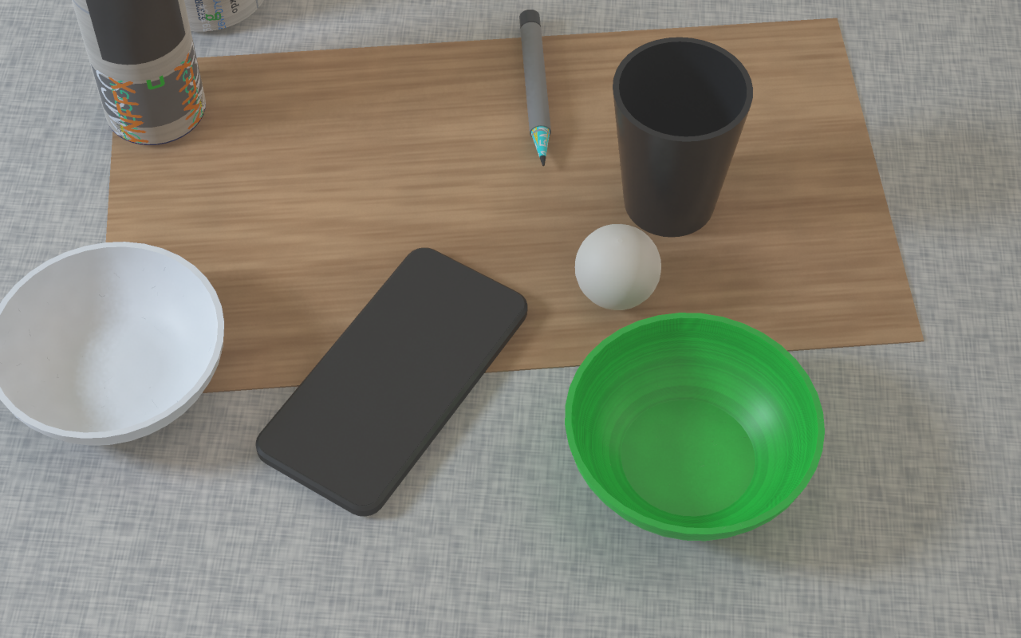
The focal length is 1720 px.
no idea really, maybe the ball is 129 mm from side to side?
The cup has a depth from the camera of 858 mm.
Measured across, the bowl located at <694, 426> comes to 115 mm.
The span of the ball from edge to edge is 41 mm.
